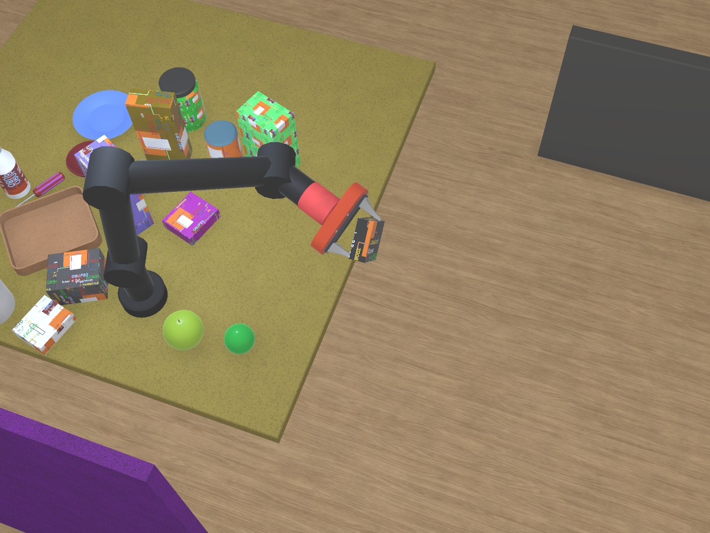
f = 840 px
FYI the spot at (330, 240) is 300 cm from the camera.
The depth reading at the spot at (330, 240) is 300 cm.
